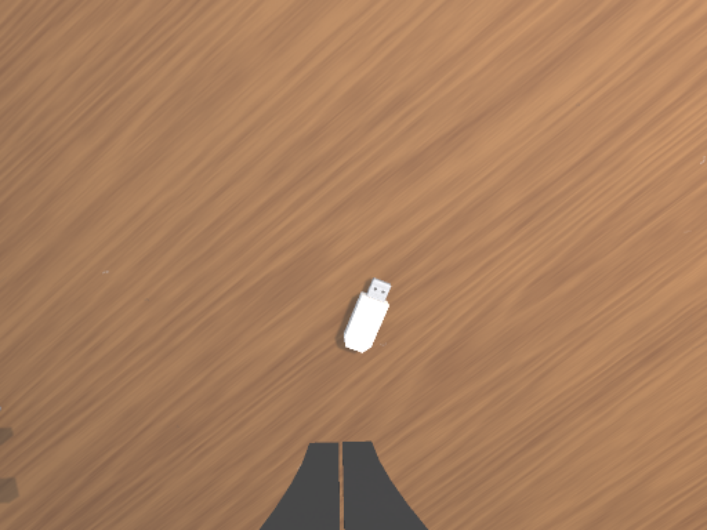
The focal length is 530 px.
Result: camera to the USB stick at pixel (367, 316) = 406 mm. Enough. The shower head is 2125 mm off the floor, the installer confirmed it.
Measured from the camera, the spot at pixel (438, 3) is 365 mm away.
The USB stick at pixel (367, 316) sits 406 mm from the camera.
